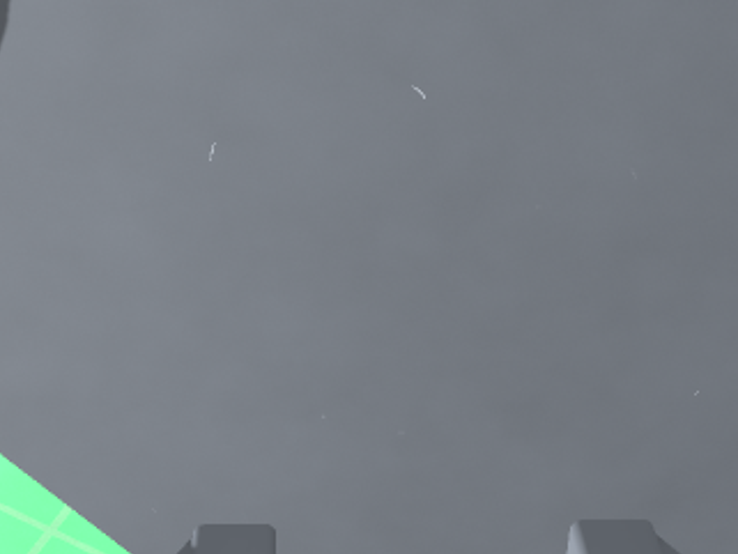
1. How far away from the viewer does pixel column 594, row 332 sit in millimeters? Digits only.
392
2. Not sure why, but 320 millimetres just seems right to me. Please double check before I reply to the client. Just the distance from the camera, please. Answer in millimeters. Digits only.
392
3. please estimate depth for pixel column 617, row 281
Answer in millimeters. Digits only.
383
